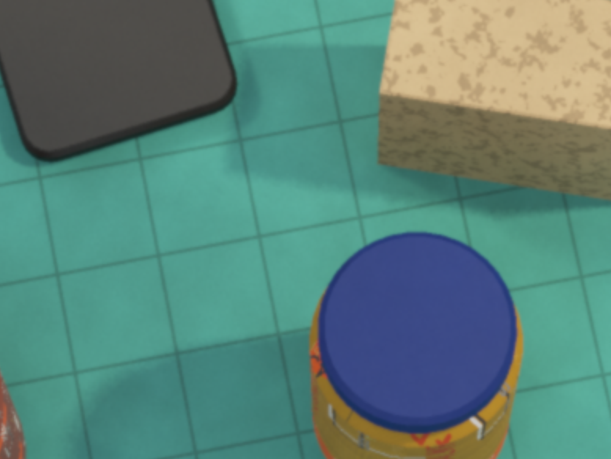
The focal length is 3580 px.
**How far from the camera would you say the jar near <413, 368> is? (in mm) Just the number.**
1021

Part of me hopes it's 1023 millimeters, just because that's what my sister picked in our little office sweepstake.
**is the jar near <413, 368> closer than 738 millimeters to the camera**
Nope.

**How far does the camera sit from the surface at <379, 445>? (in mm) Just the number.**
1042

